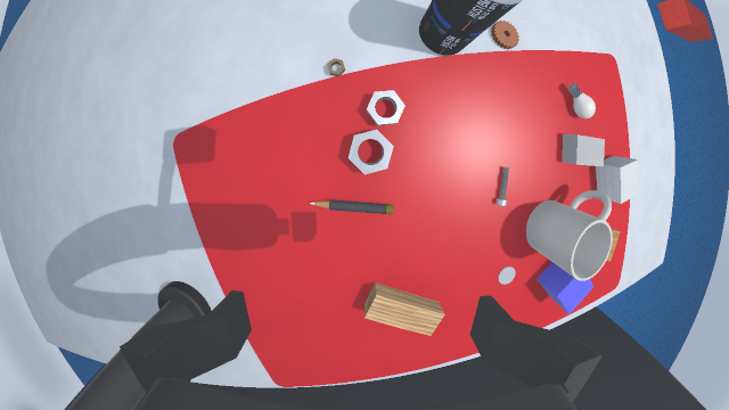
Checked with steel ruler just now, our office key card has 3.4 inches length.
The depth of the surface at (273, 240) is 11.5 inches.
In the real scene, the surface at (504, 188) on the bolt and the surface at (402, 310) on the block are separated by 6.9 inches, point to point.
